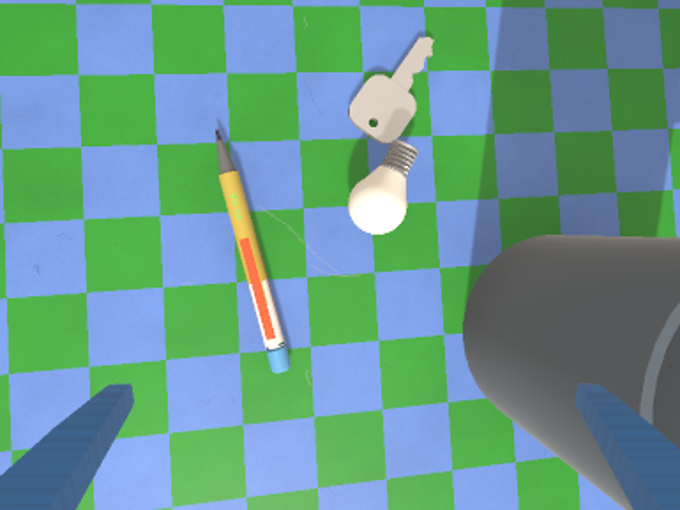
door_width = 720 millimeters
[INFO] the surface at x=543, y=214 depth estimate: 232 millimeters.
